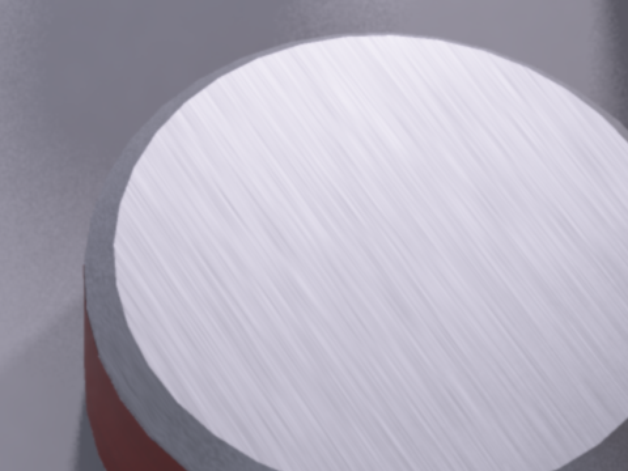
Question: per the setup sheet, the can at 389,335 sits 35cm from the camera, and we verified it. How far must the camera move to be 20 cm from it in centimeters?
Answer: 15 cm.

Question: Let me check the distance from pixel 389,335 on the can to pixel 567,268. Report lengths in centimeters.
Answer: 2.7 cm.

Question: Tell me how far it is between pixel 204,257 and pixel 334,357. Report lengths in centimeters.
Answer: 2.3 cm.

